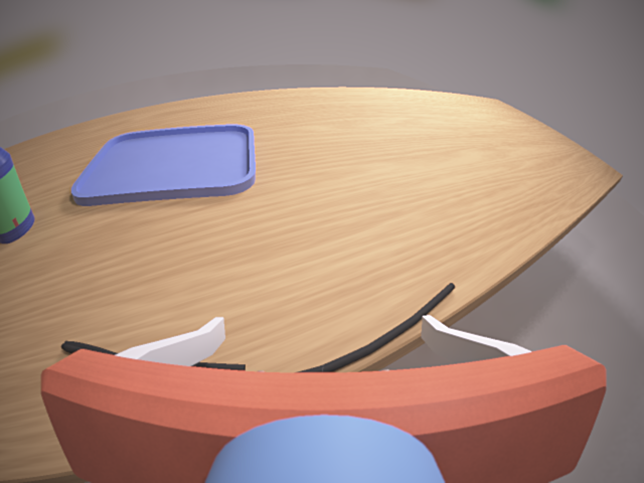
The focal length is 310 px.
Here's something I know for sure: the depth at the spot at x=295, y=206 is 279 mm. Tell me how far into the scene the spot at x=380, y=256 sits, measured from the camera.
The depth is 242 mm.

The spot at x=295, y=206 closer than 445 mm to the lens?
yes

